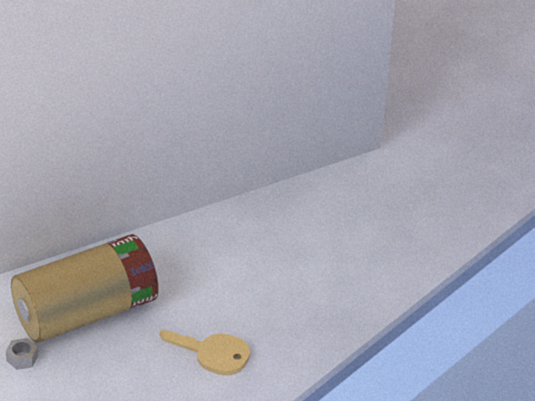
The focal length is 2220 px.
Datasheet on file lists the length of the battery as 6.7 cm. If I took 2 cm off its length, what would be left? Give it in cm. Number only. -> 4.7
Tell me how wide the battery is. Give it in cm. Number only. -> 3.2
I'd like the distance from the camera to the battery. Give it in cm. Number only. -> 101.3
